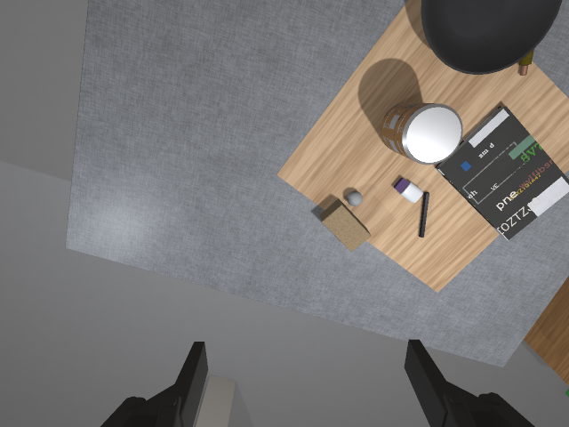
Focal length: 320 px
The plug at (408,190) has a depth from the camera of 0.51 m.
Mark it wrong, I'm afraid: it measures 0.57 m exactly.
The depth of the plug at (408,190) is 0.57 m.
